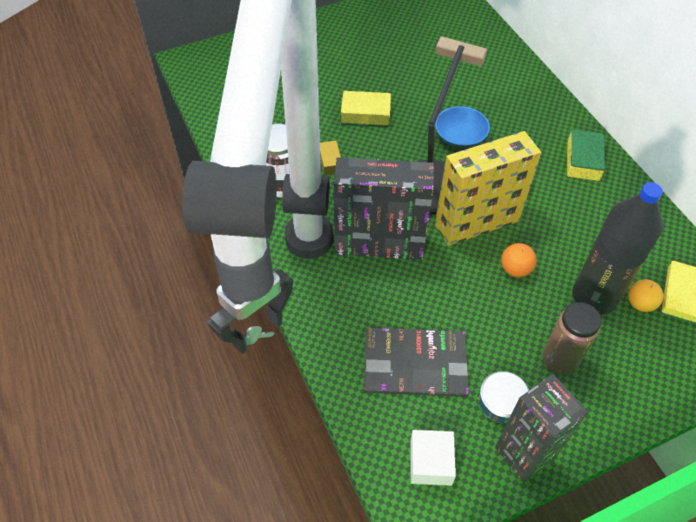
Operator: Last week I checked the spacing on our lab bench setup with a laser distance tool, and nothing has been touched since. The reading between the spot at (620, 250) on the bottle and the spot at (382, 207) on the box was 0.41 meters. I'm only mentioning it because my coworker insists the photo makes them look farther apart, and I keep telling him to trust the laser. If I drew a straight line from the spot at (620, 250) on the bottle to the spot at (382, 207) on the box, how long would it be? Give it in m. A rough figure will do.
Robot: 0.41 meters
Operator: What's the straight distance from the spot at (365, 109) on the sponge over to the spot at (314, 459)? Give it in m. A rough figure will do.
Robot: 0.93 meters
